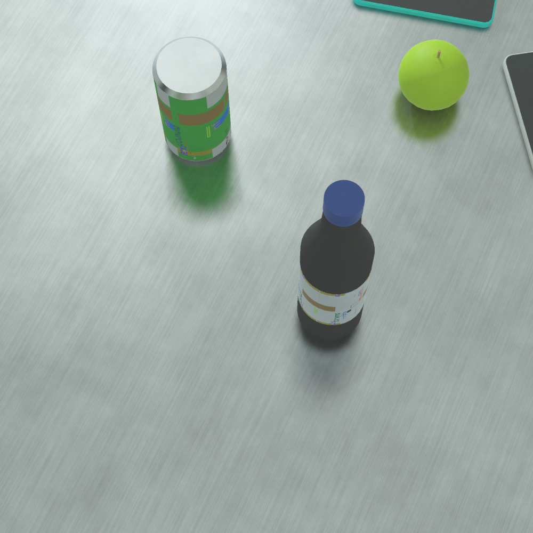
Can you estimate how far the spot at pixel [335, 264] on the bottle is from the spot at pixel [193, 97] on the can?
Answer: approximately 21.6 centimetres
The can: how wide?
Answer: approximately 6.4 centimetres
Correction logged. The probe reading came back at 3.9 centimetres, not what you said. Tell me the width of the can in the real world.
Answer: 3.9 centimetres
